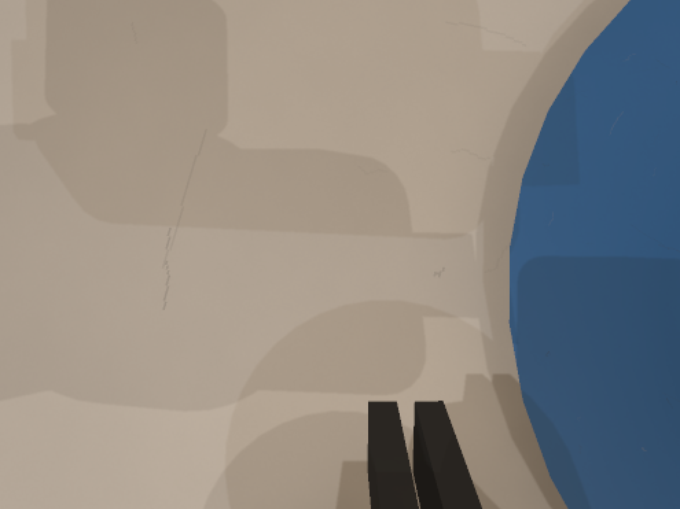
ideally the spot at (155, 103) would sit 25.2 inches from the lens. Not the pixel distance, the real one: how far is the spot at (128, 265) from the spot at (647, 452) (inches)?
5.5 inches
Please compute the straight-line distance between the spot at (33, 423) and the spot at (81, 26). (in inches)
4.5 inches
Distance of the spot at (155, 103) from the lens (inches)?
6.4 inches
